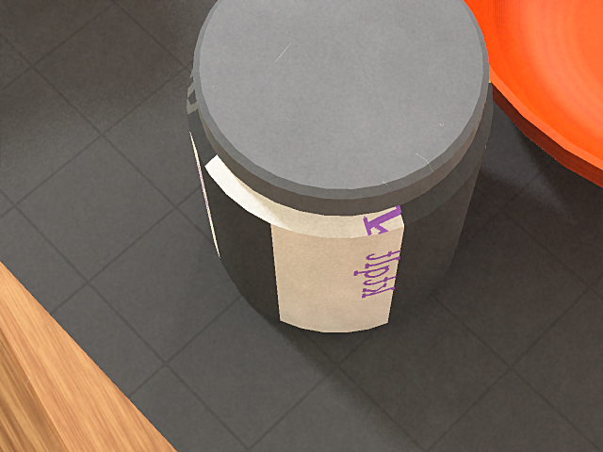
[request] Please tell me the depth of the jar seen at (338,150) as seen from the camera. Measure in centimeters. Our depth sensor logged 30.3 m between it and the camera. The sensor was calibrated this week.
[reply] 30.3 m can't be right. It looks like about 30.3 centimetres.
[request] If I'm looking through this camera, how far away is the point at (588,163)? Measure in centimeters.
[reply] 36.2 centimetres
